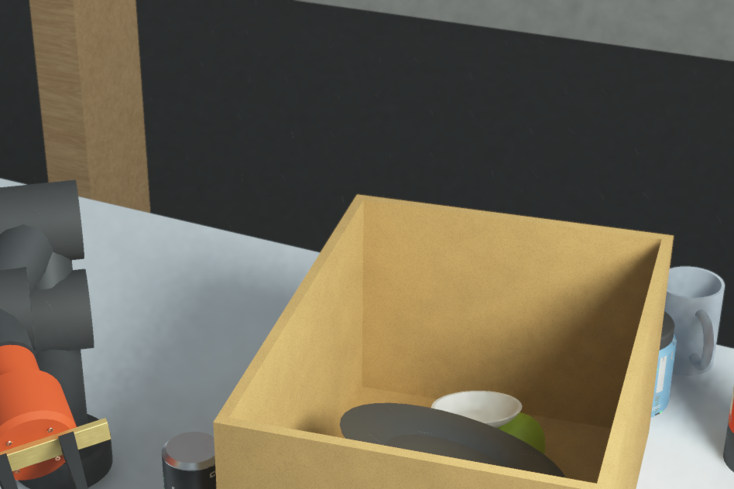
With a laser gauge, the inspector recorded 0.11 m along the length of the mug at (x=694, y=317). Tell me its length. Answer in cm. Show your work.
Actual size = 11.0 cm, as given
No estimate is needed, so the answer is 11.0 cm.
